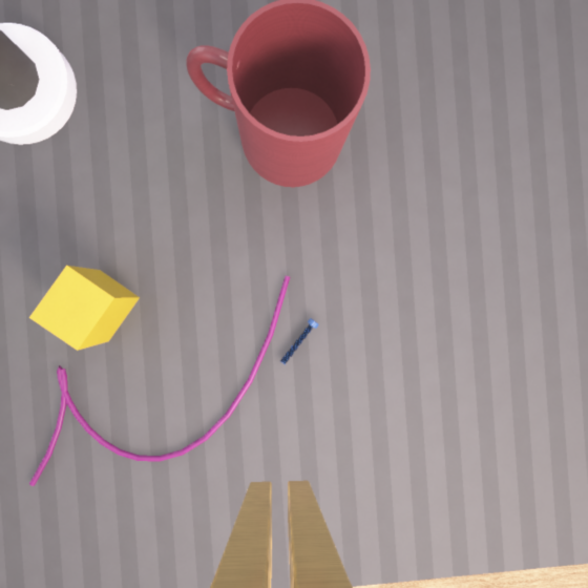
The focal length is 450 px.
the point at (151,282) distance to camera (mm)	377
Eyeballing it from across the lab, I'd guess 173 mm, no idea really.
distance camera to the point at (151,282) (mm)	377
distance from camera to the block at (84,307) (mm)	316
